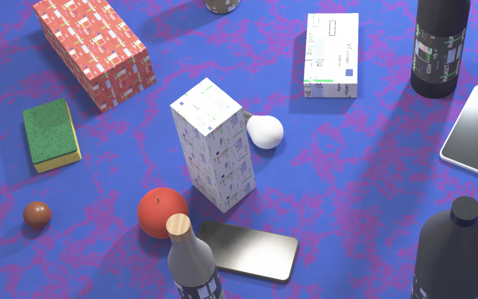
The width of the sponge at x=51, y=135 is 7.7 cm.
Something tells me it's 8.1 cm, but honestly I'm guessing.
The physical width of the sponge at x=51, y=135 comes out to 7.7 cm.
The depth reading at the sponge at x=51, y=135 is 137.1 cm.
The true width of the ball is 4.2 cm.
